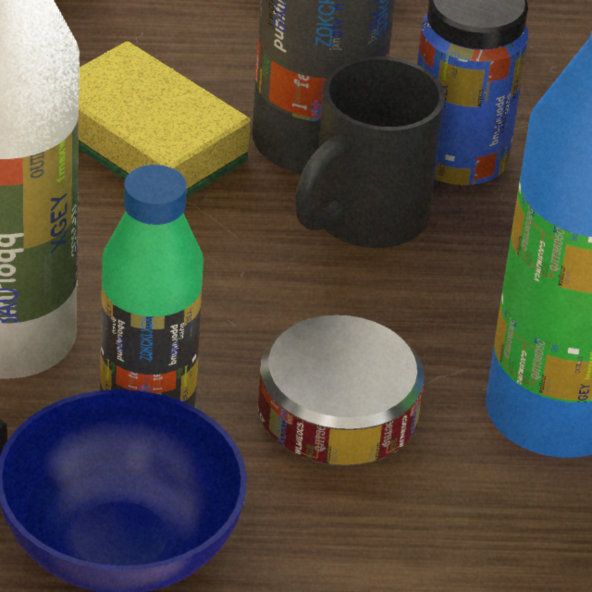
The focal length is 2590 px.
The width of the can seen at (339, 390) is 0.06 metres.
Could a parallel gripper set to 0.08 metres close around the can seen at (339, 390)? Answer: yep
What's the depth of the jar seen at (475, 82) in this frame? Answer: ~1.05 metres
